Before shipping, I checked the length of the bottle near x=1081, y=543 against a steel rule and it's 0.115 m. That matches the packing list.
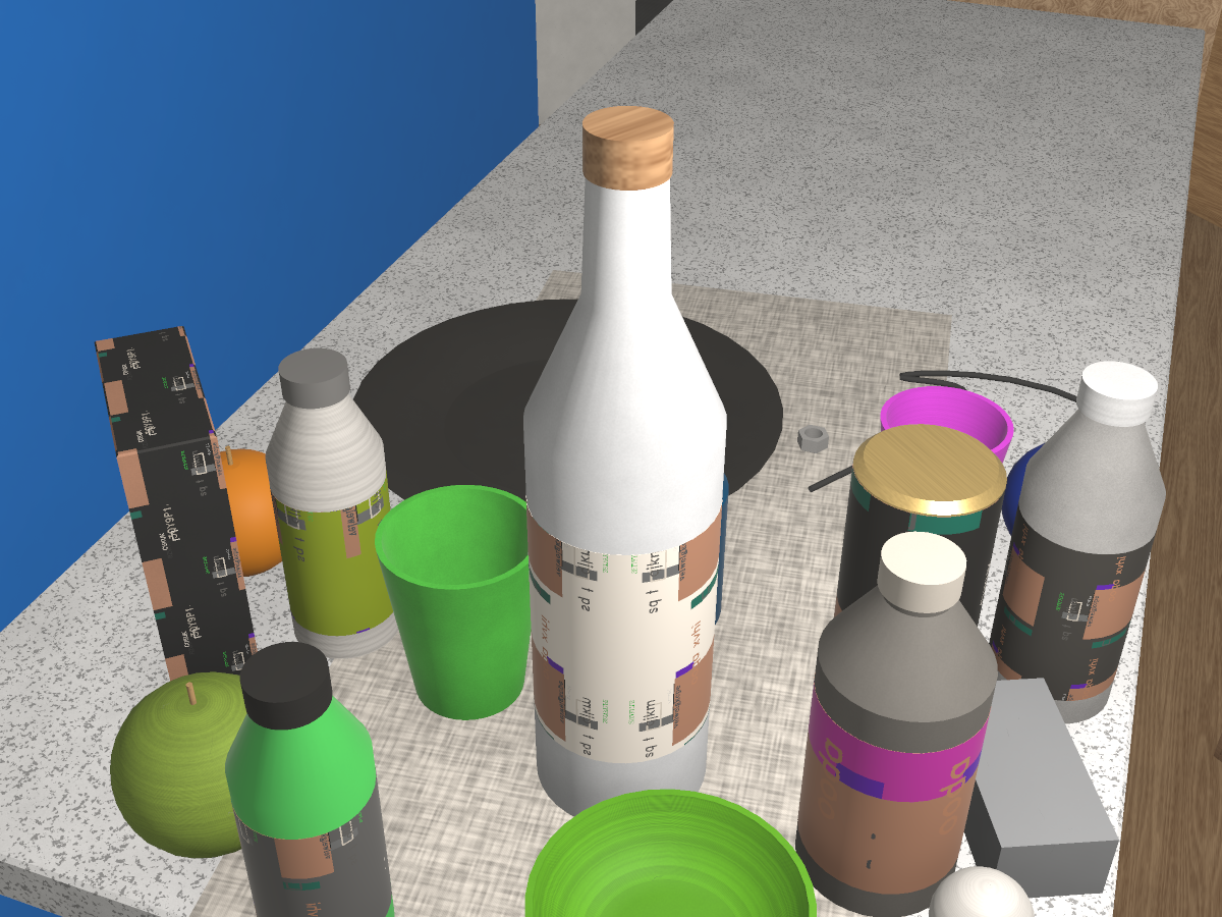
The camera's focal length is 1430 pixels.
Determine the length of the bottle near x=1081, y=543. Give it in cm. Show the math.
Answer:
Physical size = 11.5 cm (your figure)
So the length is 11.5 cm.
